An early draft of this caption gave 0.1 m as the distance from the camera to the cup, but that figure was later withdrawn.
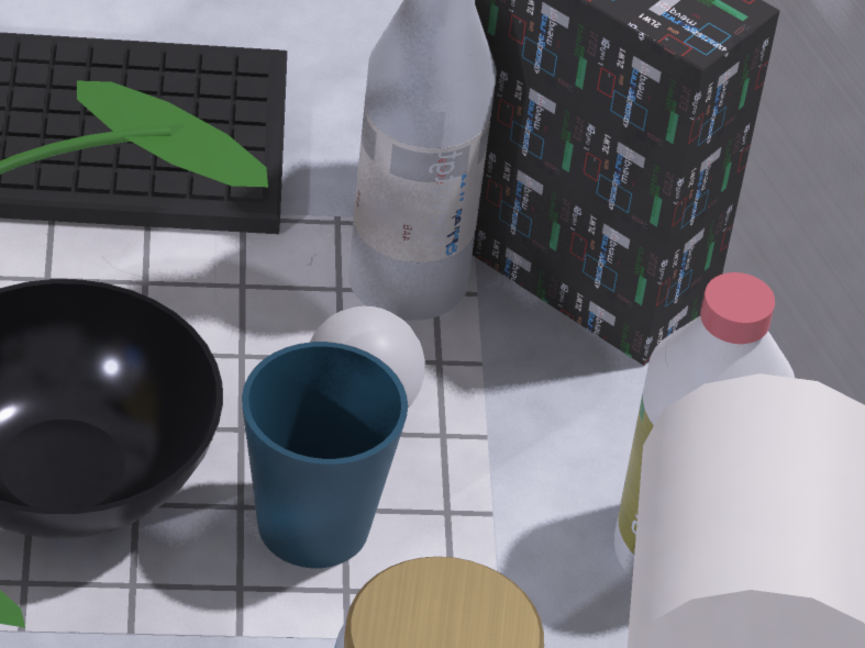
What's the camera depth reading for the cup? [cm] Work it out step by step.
Real size ≈ 6.6 cm
Opposite edges: (245, 430), (387, 476)
Apparent size = √((387 − 245)² + (476 − 430)²) = 149 px
Focal length ≈ 3010 px
Distance = focal length × real size / apparent size = 3010 × 6.6 / 149 = 133.3 cm
